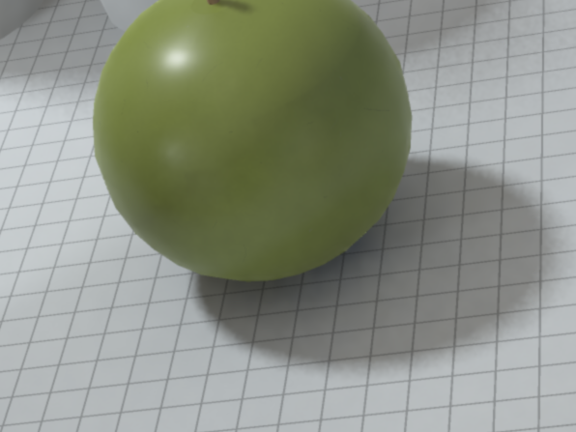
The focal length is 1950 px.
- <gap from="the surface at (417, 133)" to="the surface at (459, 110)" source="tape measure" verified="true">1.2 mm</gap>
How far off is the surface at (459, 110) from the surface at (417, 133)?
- It looks closer to 1.2 cm, so I'd double-check that 1.2 mm.
